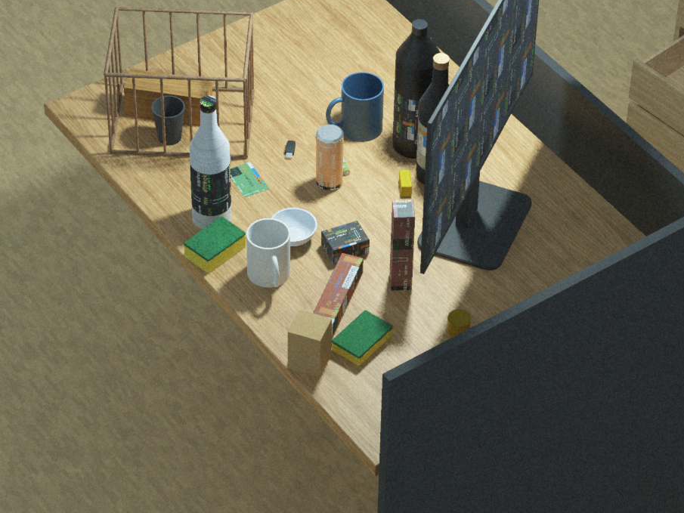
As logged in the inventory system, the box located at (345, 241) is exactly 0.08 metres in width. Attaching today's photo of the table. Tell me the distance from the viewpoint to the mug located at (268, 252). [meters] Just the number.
4.41

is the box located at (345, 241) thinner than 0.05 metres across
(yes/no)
No.

